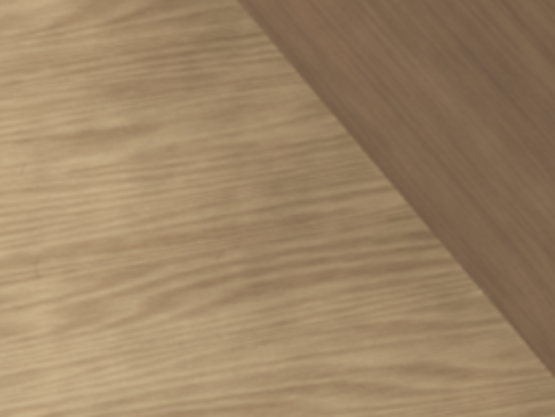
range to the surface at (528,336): 76.9 centimeters.
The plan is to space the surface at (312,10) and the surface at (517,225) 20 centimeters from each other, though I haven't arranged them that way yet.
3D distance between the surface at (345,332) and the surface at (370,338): 1.1 centimeters.
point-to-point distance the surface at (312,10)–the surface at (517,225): 13.4 centimeters.
